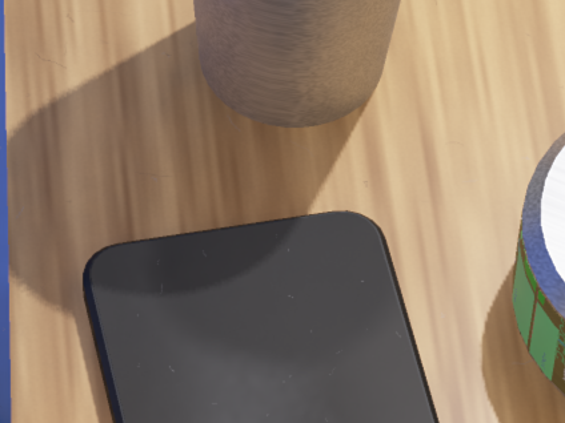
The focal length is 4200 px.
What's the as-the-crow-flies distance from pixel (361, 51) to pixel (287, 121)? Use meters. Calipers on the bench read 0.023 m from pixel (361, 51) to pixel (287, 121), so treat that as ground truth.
0.023 m
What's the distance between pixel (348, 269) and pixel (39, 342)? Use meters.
around 0.058 m
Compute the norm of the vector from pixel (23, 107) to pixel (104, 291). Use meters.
around 0.051 m
